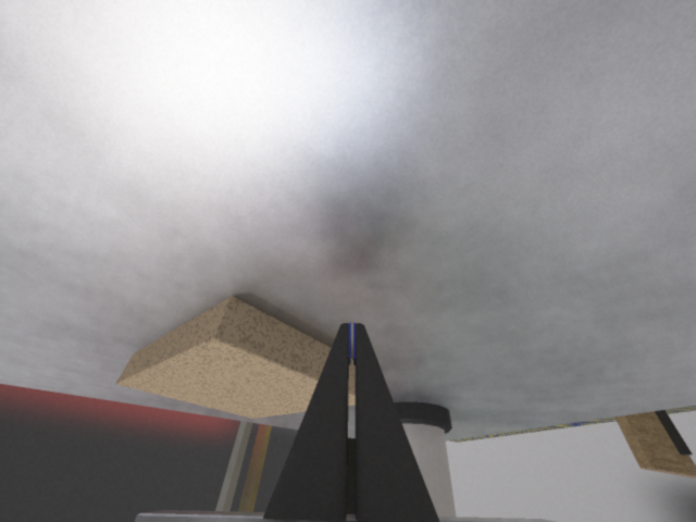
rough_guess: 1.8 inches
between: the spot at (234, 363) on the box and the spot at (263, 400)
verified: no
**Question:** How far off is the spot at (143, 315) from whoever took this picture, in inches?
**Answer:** Around 7.4 inches

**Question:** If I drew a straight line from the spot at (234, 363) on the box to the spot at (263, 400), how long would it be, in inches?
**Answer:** Around 3.5 inches

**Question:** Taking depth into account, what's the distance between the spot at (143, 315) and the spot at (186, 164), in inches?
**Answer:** Around 5.7 inches

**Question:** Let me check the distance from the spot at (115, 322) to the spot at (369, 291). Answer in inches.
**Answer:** Around 7.6 inches

